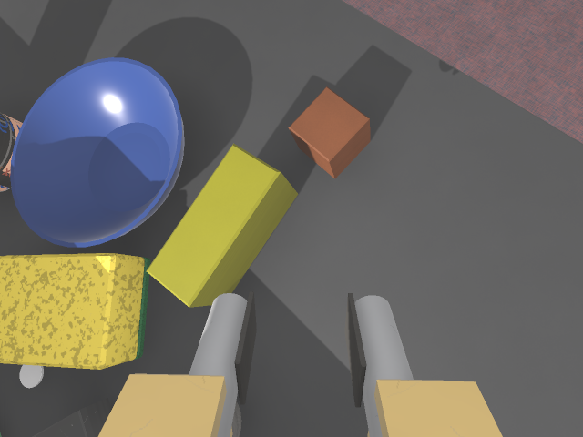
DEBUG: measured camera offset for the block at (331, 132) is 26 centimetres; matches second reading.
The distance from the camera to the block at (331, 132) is 26 centimetres.
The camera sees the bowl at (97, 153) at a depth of 36 centimetres.
